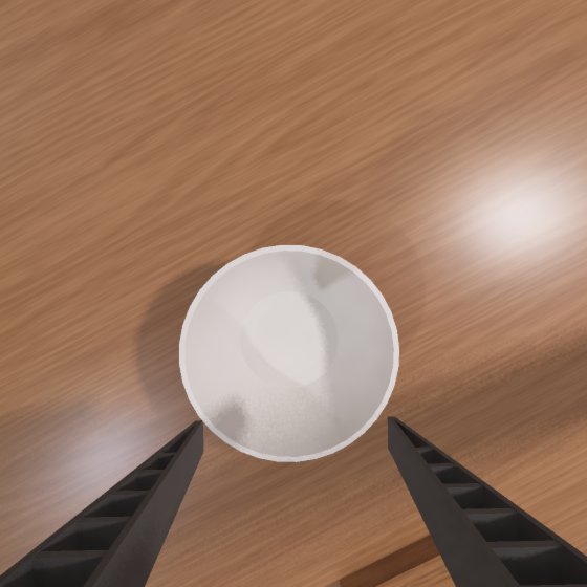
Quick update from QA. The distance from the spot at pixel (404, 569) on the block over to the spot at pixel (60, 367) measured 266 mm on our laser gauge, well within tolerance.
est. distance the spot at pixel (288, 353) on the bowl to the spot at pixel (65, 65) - 233 mm
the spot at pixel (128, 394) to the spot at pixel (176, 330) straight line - 55 mm
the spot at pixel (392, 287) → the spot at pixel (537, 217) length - 107 mm
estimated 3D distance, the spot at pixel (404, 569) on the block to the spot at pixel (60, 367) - 266 mm
